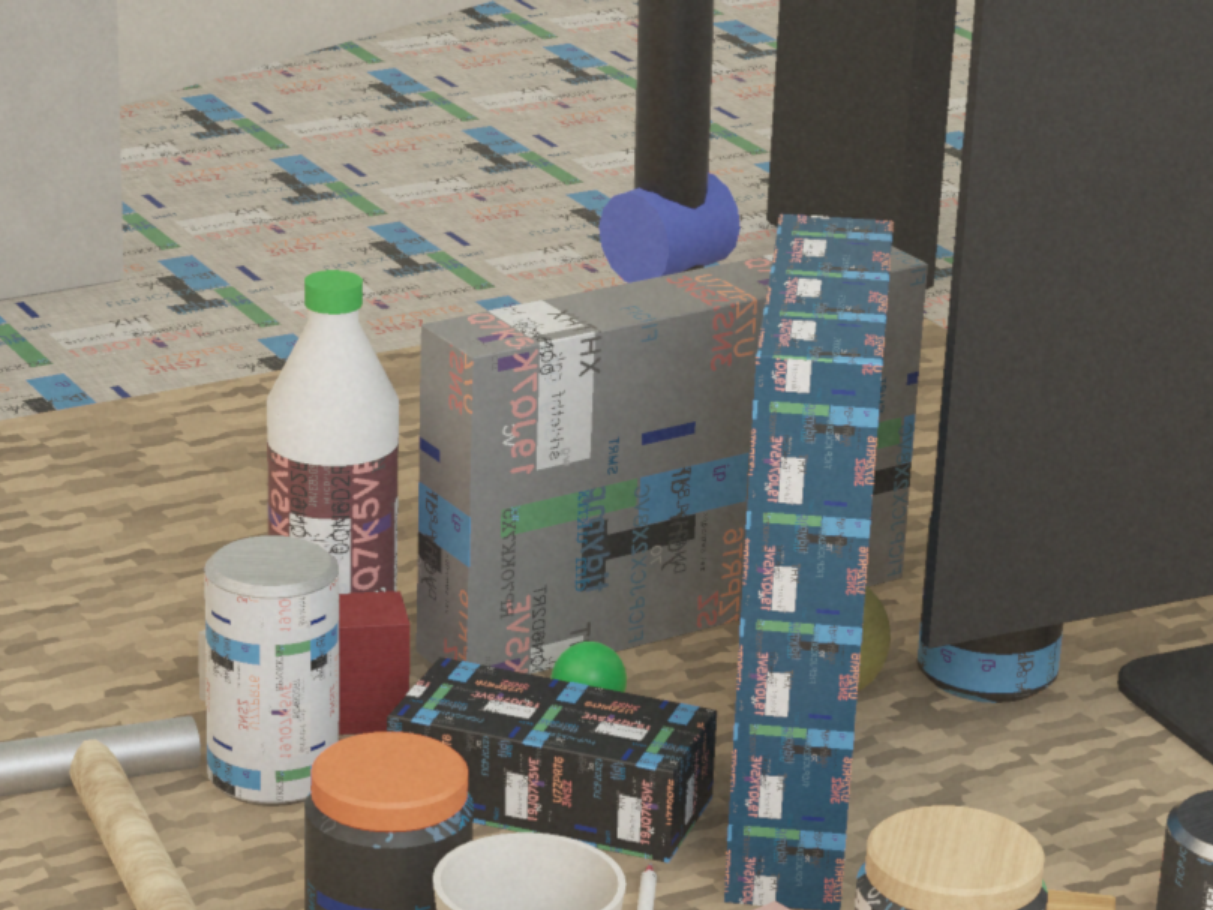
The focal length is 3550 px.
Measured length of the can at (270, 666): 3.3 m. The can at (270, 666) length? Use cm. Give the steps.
3.3 m can't be right, so I'll go by the picture.
Distance from the camera ≈ 176.0 cm
Edges: (272, 535), (272, 805)
Span in the image = 805 − 535 = 270 px
True span = distance from the camera × span in the image ÷ focal length = 176.0 × 270 ÷ 3550 = 13.4 cm
